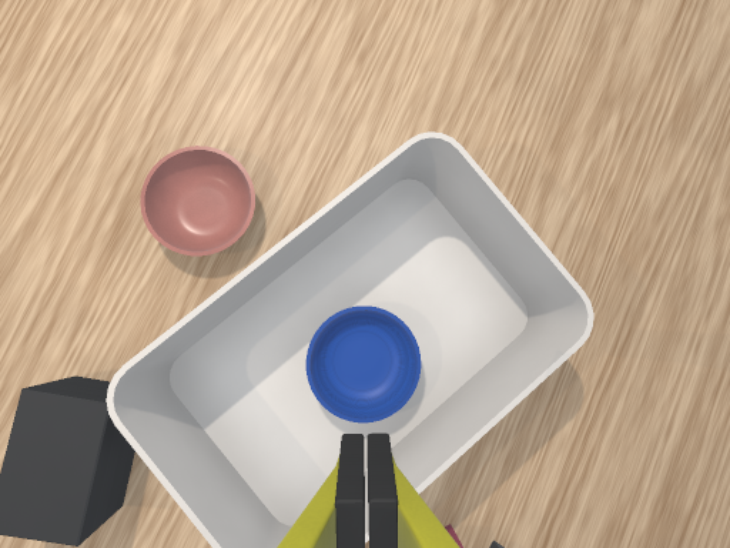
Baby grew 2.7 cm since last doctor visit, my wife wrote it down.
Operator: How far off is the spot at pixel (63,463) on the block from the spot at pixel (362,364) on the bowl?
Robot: 19.7 cm
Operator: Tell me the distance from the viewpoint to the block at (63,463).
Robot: 26.4 cm
